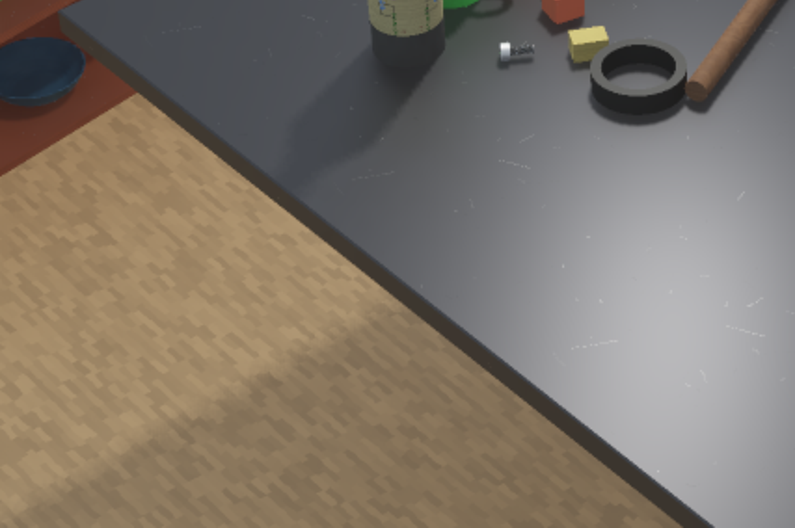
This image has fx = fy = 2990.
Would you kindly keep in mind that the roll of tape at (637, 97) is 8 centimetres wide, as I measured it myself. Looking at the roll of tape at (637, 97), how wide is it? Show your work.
Real size = 8.0 cm (as stated)
So the width is 8.0 cm.
